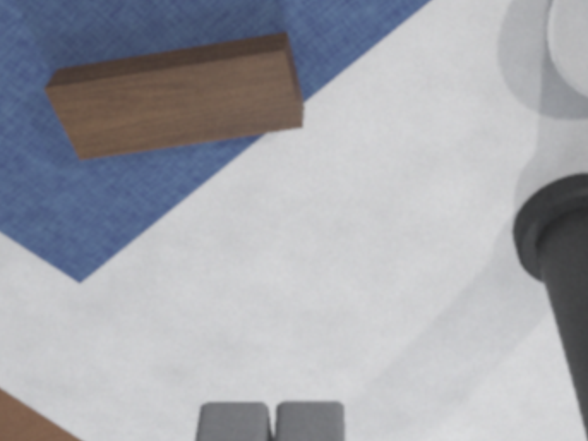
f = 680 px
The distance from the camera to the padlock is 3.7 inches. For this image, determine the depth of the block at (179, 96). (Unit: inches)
15.7
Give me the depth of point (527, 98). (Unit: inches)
16.2
